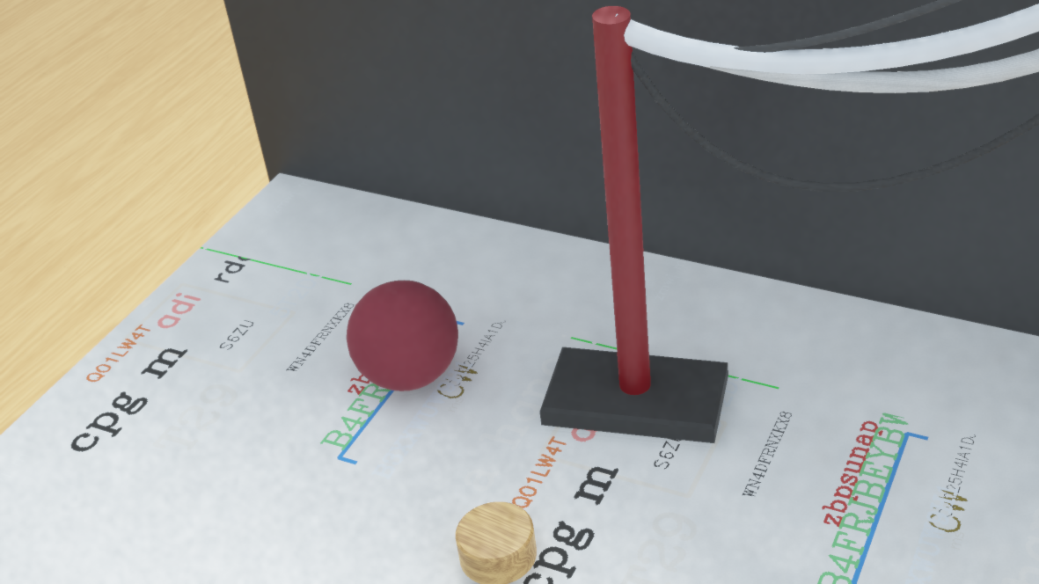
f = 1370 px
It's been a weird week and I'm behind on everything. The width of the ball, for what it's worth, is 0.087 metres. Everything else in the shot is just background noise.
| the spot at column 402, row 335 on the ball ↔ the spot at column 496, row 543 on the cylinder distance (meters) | 0.195 |
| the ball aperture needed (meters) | 0.087 |
